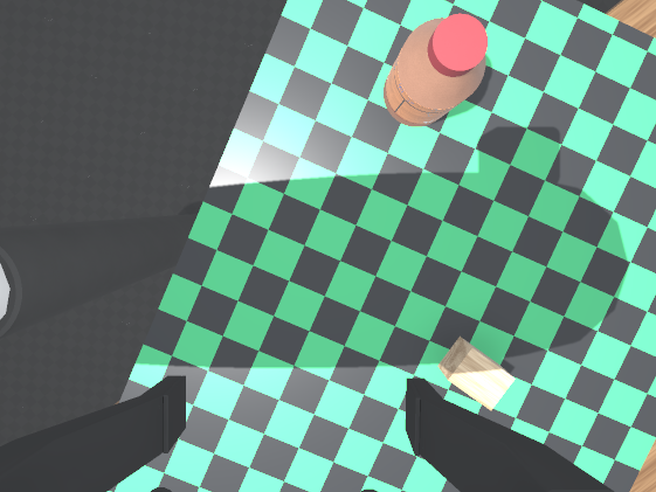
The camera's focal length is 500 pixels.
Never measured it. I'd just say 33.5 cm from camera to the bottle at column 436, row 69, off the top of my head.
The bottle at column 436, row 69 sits 28 cm from the camera.
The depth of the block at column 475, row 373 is 37.3 cm.
